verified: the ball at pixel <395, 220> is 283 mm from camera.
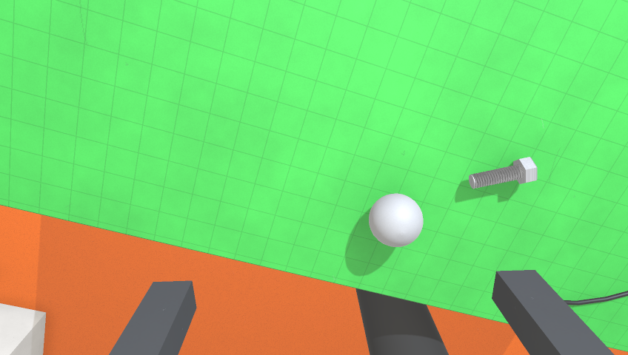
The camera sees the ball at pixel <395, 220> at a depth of 283 mm.
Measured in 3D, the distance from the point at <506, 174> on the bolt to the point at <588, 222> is 104 mm.
